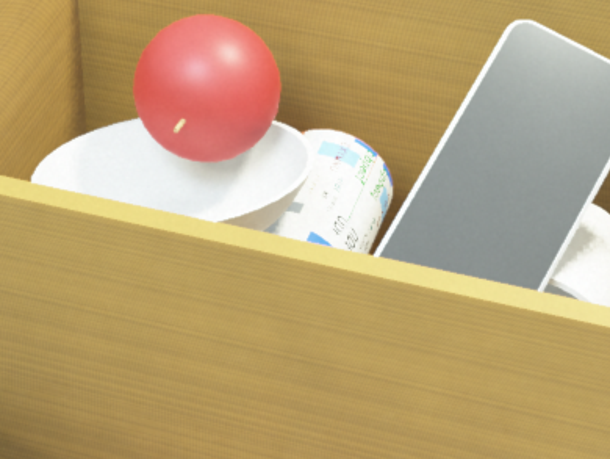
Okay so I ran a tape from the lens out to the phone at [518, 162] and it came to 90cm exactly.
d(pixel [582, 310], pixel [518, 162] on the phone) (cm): 14.8
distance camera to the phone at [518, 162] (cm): 90
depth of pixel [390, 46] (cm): 101.4
